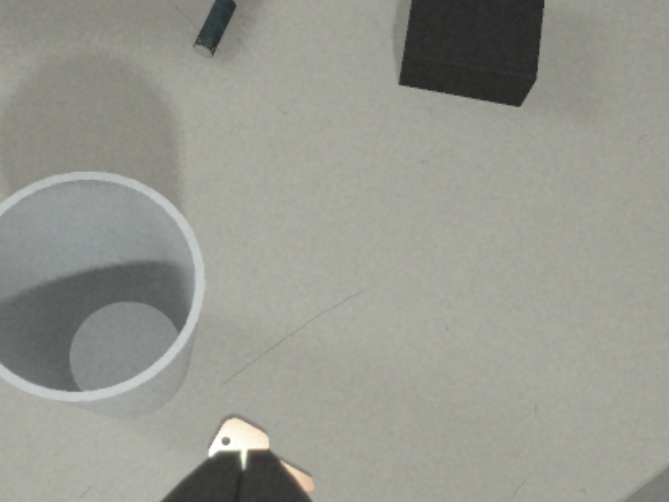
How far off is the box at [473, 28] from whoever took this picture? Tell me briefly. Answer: 416 mm.
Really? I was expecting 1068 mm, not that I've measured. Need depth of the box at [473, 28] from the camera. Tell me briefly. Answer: Somewhere near 416 mm.
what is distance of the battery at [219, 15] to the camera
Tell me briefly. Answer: Close to 425 mm.
